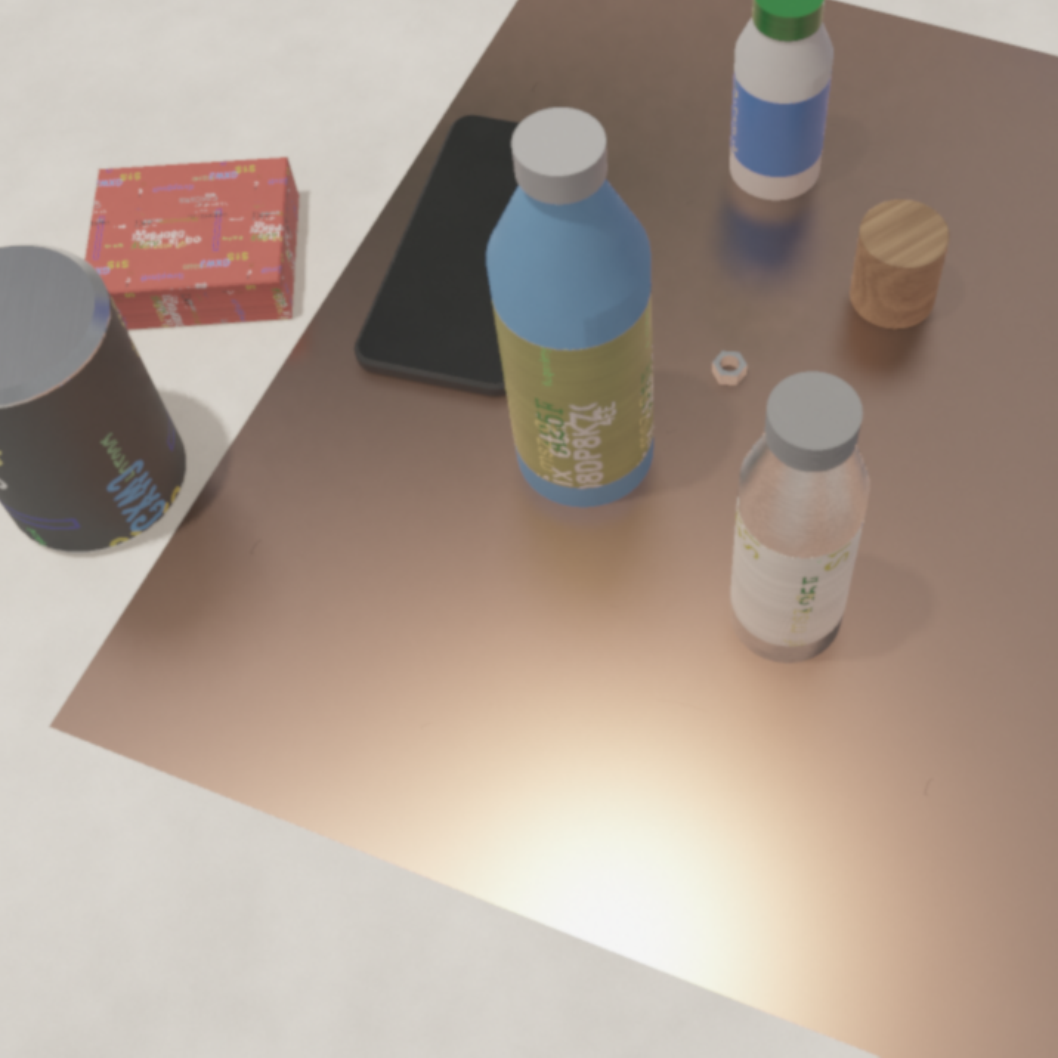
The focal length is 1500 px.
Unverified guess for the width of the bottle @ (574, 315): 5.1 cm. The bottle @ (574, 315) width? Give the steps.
Distance ~ 52.8 cm
Endpoints: (493, 311), (650, 303)
Size in the image = sqrt((650 - 493)**2 + (311 - 303)**2) = 157 px
Physical size = distance * size in the image / focal length = 52.8 * 157 / 1500 = 5.5 cm
